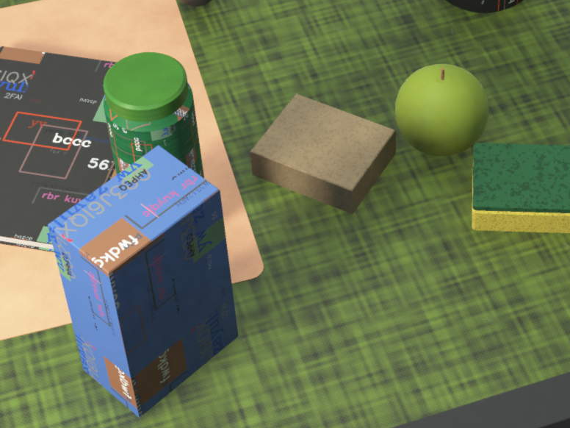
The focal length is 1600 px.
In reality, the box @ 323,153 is 3.6 in wide.
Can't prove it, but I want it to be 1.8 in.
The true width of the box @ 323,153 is 3.6 in.
